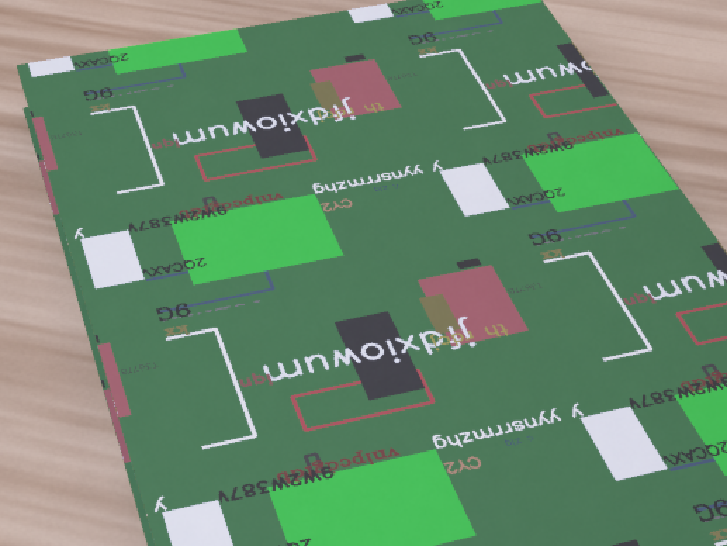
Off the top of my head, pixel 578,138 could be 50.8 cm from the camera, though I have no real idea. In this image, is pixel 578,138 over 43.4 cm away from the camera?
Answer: no
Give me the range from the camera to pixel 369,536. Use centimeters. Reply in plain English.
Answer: It's 28.6 cm away.
